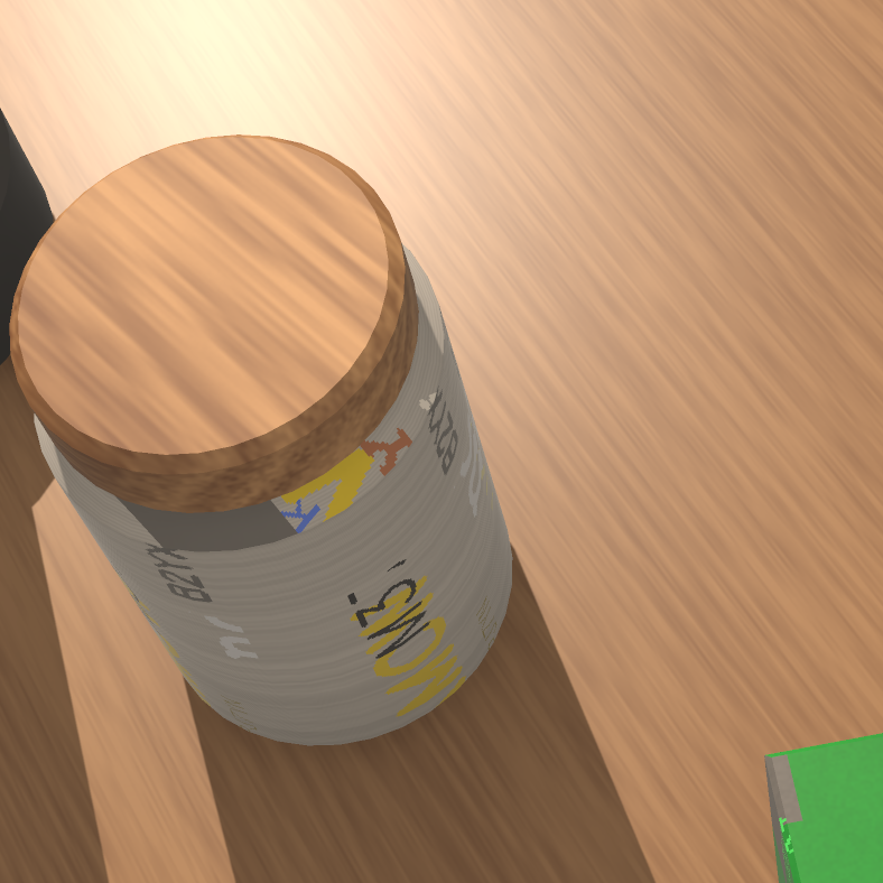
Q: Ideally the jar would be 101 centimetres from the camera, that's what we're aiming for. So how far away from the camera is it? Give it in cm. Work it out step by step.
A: Physical size ~ 6.0 cm
Opposite edges: (76, 509), (459, 376)
Apparent size = sqrt((459 - 76)**2 + (509 - 376)**2) = 405 px
Focal length ~ 2170 px
Distance = focal length * physical size / apparent size = 2170 * 6.0 / 405 = 32.1 cm
